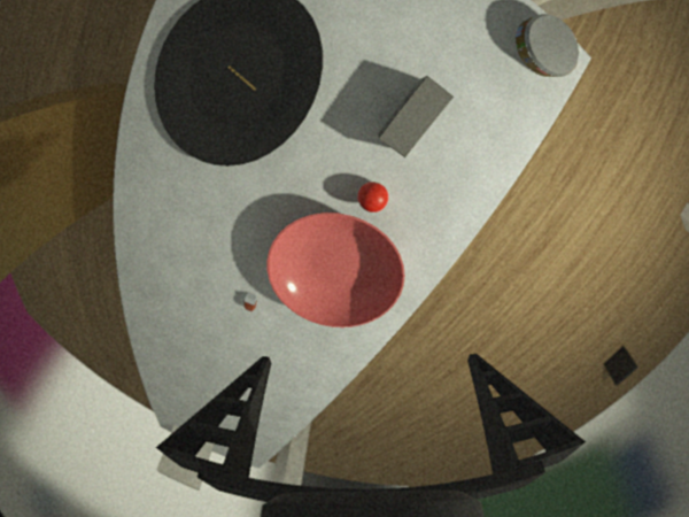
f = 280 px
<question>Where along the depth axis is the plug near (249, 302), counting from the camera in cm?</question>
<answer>about 47.1 cm</answer>
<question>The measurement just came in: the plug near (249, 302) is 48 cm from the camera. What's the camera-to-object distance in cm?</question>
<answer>48 cm</answer>
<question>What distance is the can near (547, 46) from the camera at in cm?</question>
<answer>about 19.9 cm</answer>
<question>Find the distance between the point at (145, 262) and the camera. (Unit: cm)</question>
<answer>about 48.5 cm</answer>
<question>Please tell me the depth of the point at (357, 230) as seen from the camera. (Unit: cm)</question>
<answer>about 38.9 cm</answer>
